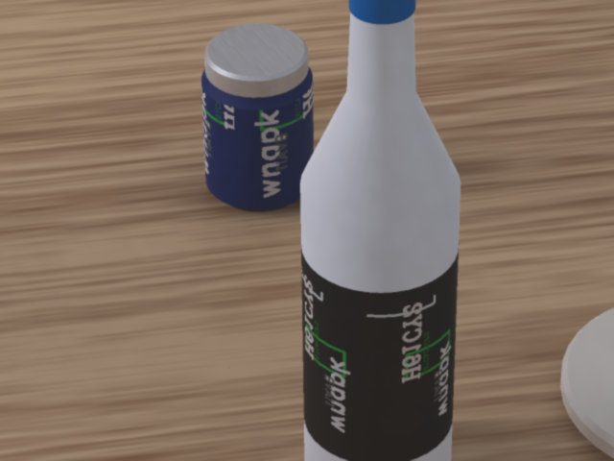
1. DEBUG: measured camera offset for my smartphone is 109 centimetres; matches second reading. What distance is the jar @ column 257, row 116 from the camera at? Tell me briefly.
Approximately 137.7 centimetres.
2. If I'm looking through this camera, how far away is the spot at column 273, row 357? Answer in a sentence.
It's 131.9 centimetres away.
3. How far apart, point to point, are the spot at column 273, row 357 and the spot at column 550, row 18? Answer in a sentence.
It's about 39.1 centimetres.
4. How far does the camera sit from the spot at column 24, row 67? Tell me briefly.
Roughly 155.3 centimetres from the viewpoint.
